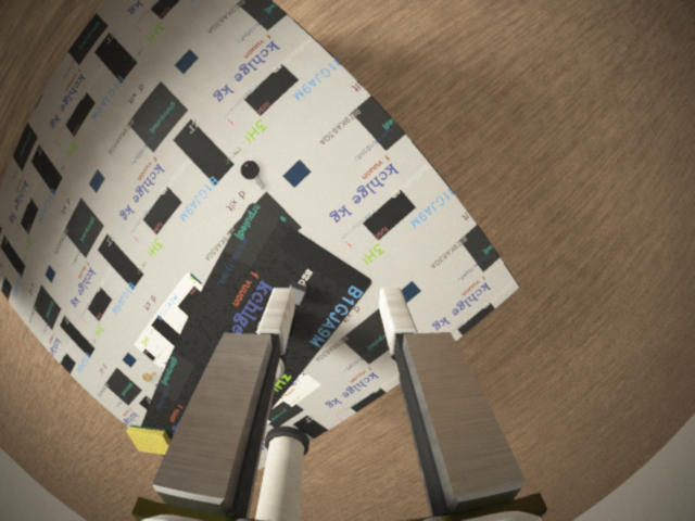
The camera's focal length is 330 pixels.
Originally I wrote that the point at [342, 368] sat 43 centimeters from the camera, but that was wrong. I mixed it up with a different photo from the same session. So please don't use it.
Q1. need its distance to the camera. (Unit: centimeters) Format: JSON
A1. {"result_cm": 54.1}

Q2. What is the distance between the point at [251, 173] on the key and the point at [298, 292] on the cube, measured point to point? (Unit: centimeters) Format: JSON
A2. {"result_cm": 18.2}

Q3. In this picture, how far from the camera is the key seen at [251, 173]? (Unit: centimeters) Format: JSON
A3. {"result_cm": 43.2}

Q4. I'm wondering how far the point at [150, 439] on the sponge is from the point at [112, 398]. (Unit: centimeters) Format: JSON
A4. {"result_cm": 12.5}

